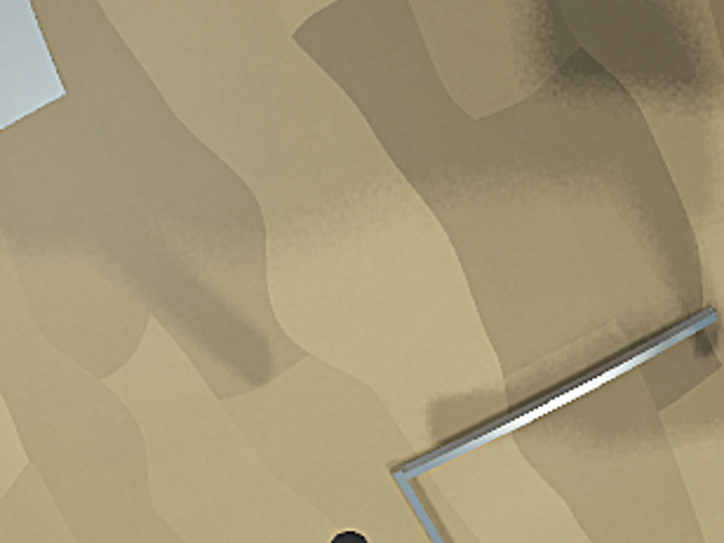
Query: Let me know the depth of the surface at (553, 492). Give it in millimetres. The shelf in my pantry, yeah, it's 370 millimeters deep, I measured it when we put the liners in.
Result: roughly 164 millimeters
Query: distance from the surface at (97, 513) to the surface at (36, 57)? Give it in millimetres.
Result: roughly 112 millimeters
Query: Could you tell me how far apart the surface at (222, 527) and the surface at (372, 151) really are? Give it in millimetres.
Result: roughly 99 millimeters
